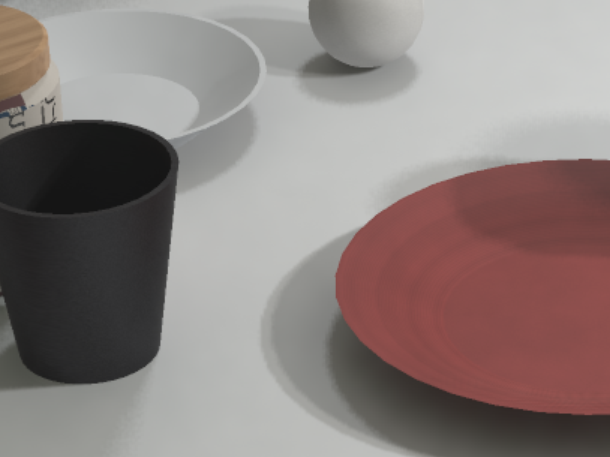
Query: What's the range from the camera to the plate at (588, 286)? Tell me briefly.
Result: Close to 127.2 cm.
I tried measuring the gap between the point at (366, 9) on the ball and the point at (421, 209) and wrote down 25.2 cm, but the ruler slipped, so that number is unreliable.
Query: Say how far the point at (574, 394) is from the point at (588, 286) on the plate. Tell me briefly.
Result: Roughly 8.9 cm.
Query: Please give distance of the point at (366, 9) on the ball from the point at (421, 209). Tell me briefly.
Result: roughly 16.4 cm
